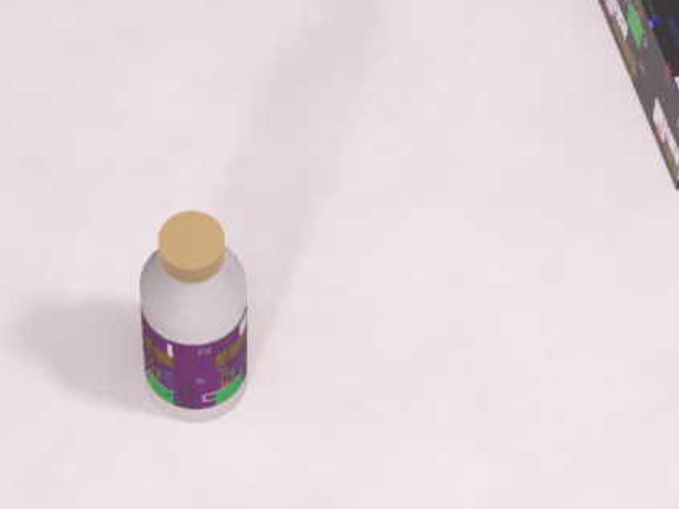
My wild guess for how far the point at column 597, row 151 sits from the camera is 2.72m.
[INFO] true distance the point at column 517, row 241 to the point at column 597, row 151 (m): 0.06
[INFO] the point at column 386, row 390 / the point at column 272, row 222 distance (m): 0.11
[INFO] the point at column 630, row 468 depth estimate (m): 2.09
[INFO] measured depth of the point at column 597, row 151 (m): 2.17
